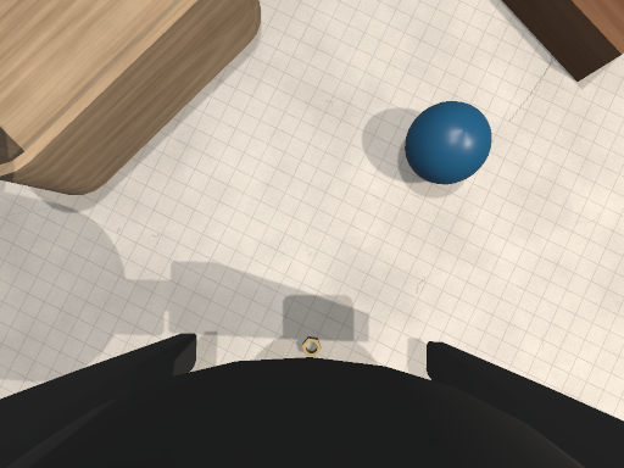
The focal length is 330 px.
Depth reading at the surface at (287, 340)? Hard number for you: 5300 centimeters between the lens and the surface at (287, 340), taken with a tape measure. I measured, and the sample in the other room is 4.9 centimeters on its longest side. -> I think there's been a mix-up: it looks like 19.4 centimeters, not 5300 centimeters.
